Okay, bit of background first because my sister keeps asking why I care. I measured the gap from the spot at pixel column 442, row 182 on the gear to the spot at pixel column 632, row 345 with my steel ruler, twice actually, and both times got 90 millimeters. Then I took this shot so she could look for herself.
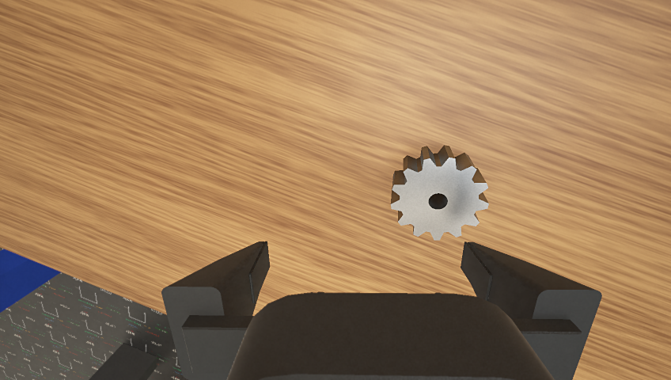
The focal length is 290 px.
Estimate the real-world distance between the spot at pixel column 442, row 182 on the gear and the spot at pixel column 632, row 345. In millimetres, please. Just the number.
90
